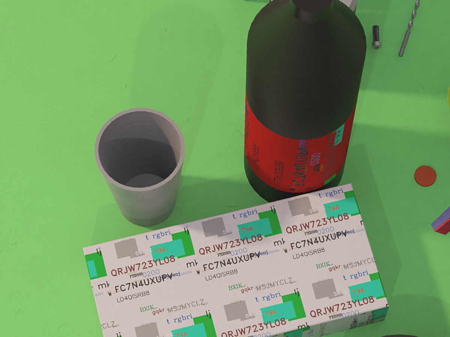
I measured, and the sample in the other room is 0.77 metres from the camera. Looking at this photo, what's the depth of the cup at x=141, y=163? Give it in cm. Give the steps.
True size ≈ 6.9 cm
Edge pixels: (107, 184), (184, 145)
Apparent size = √((184 - 107)² + (184 - 145)²) = 86 px
Focal length ≈ 1520 px
Distance from the camera = focal length × true size / apparent size = 1520 × 6.9 / 86 = 122.0 cm
